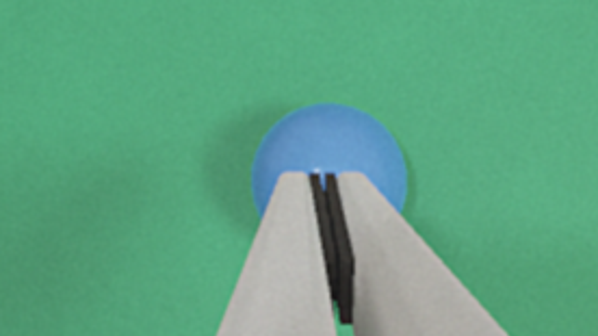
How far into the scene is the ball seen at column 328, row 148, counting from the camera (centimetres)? The depth is 21 cm.
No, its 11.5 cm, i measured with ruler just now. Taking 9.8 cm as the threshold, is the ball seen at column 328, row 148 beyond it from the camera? Yes.
